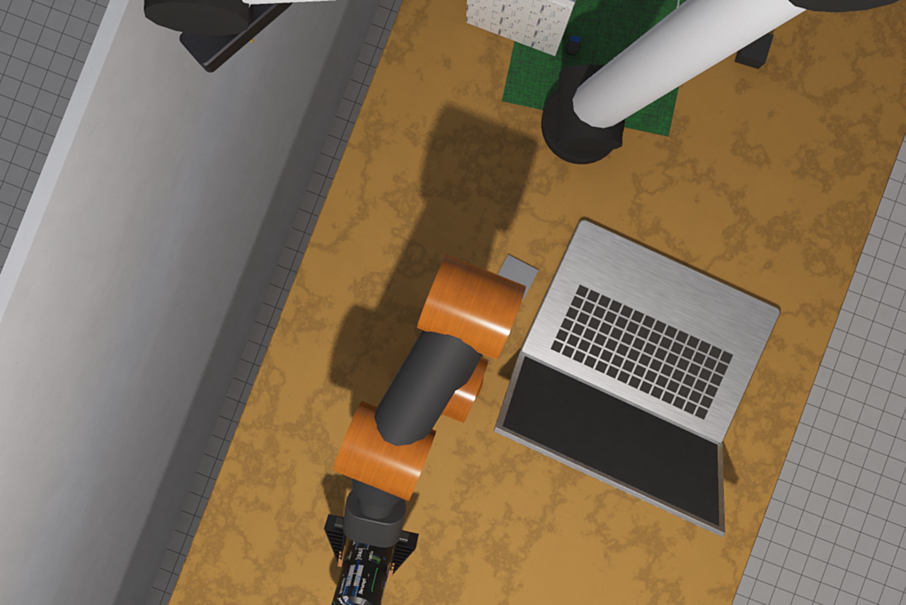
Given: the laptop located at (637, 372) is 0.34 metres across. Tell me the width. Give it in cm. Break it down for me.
Actual size ≈ 34.0 cm (given)
No estimate is needed, so the answer is 34.0 cm.
